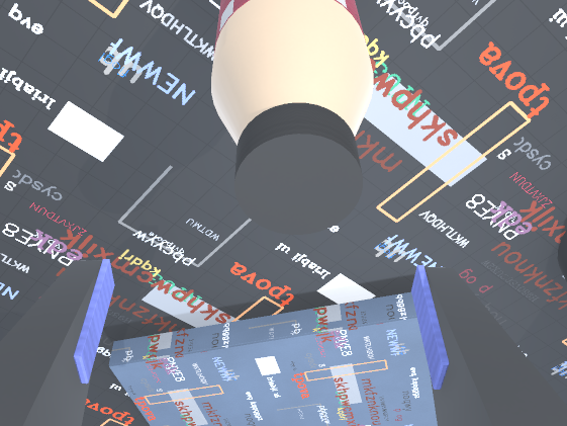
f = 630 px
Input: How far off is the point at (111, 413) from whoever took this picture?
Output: 0.477 m
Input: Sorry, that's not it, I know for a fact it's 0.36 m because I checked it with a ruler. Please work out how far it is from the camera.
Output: 0.36 m
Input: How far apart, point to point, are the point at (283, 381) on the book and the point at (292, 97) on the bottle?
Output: 0.228 m
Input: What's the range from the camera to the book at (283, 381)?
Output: 0.318 m
